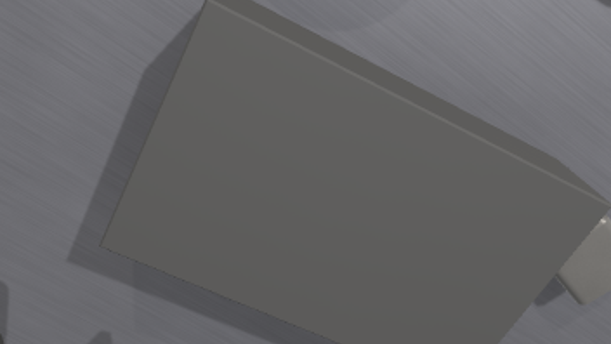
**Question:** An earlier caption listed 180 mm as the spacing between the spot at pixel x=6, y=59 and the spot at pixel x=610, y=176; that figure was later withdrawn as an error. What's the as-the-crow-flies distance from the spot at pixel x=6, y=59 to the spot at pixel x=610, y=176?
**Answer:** approx 249 mm

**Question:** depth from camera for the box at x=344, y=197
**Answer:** Somewhere near 180 mm.

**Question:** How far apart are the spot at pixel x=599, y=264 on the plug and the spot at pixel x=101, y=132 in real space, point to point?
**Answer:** The distance is about 213 mm.

